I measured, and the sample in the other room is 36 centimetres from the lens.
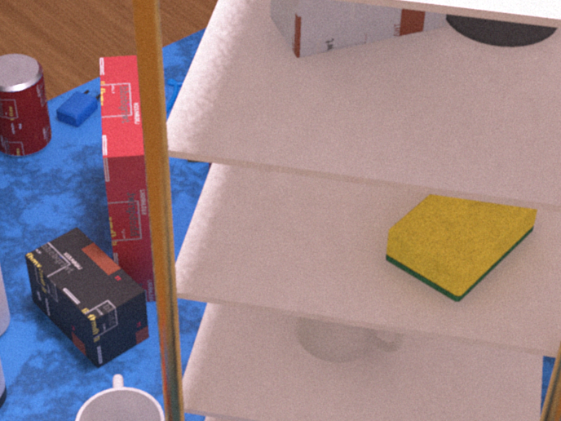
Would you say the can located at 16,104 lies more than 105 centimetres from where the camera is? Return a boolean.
True
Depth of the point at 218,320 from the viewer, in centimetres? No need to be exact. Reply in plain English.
The depth is 111 centimetres.
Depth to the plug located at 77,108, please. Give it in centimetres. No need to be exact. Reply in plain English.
I'd say 154 centimetres.
